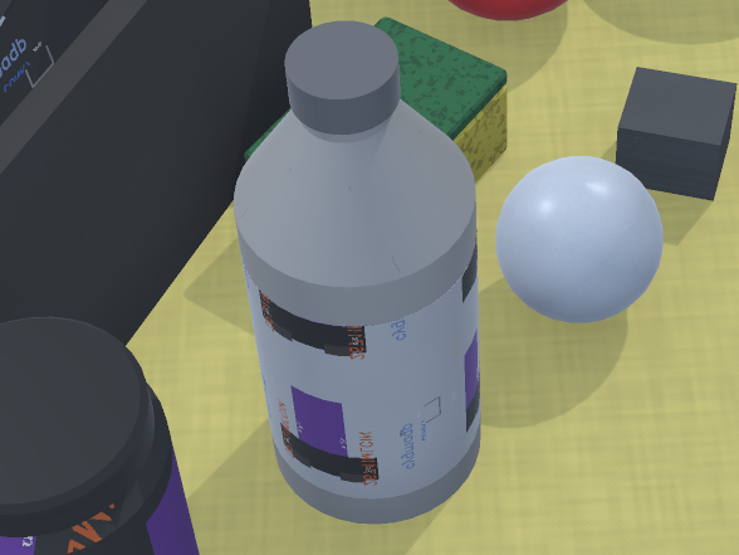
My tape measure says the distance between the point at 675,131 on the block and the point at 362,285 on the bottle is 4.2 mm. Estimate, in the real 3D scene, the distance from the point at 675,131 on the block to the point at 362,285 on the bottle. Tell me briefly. About 199 mm, going by the photo. Is 4.2 mm a typo?
